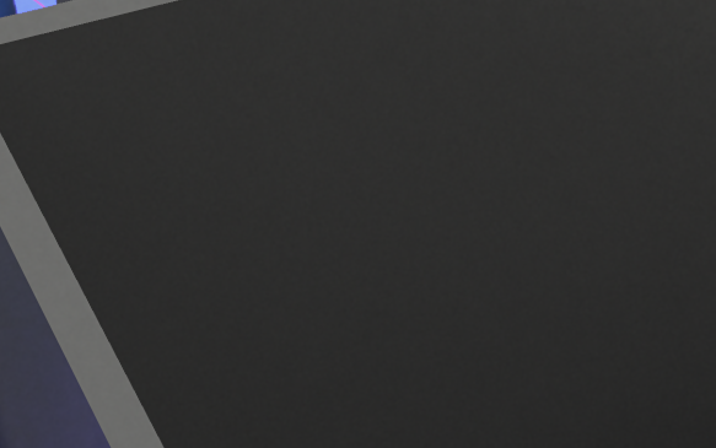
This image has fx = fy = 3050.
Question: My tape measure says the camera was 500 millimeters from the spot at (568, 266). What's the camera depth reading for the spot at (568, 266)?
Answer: 500 millimeters

